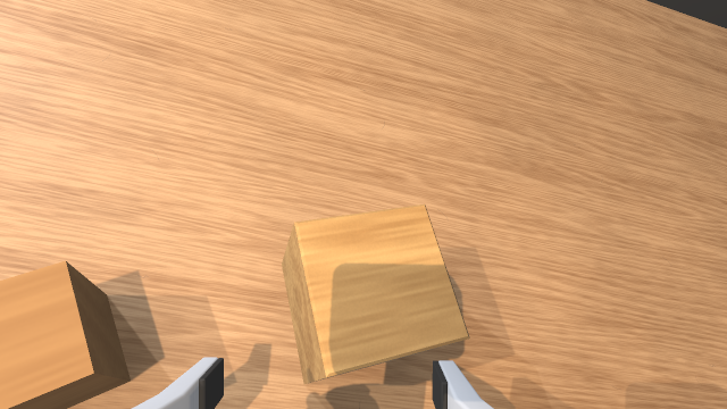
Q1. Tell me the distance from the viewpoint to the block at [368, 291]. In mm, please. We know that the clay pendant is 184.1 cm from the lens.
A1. It's roughly 151 millimetres from the lens.

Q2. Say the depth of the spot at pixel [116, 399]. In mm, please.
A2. I'd estimate 164 millimetres.

